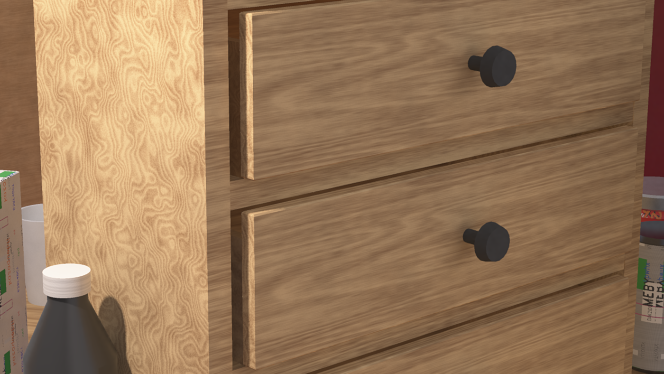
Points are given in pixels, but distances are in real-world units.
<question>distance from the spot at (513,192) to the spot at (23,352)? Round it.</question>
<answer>16 inches</answer>
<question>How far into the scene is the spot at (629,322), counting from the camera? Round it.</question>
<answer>46 inches</answer>
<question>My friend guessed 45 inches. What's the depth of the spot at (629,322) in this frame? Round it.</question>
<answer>46 inches</answer>
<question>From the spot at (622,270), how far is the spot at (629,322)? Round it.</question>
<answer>2 inches</answer>
